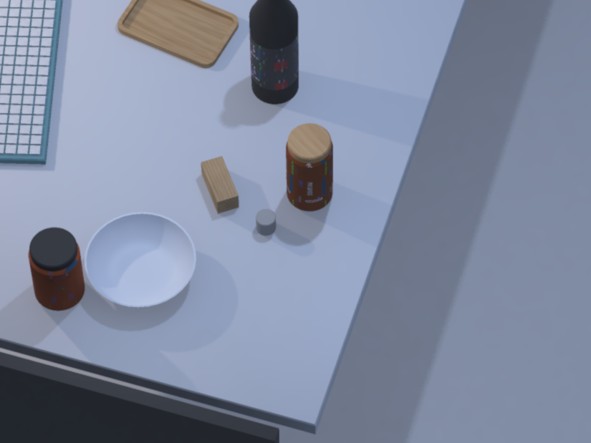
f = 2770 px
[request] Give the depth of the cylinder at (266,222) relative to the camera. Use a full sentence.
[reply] The range from the camera to the cylinder at (266,222) is 4.27 m.
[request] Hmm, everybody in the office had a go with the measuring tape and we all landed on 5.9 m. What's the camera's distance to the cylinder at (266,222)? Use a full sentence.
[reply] The range from the camera to the cylinder at (266,222) is 5.9 m.
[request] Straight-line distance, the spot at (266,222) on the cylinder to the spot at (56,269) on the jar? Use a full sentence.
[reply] The segment joining the spot at (266,222) on the cylinder and the spot at (56,269) on the jar has a length of 0.48 m.
